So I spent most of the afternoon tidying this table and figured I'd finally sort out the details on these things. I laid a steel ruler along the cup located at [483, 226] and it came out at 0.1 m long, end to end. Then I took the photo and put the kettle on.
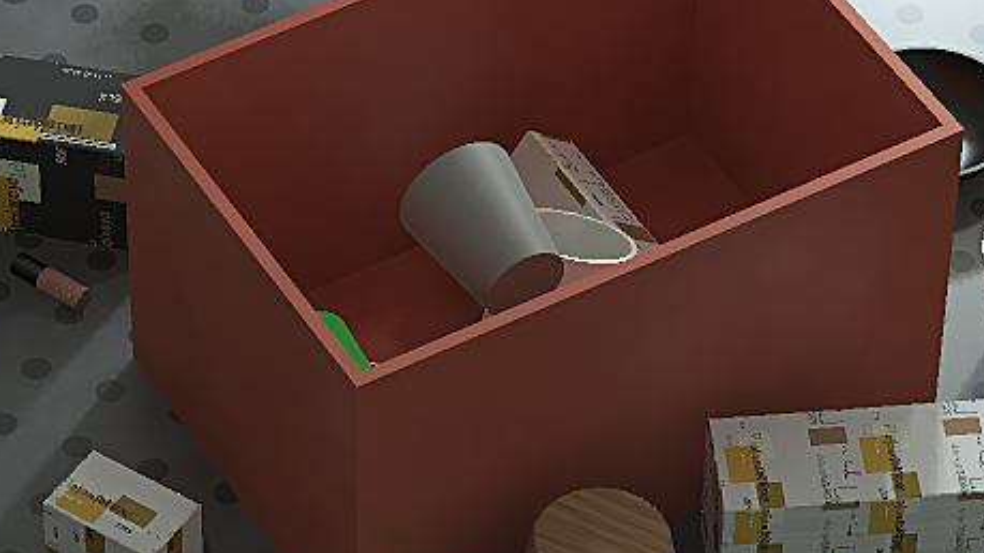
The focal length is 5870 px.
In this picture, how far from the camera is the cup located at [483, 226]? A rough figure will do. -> about 3.5 m
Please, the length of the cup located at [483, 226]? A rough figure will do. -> 0.1 m
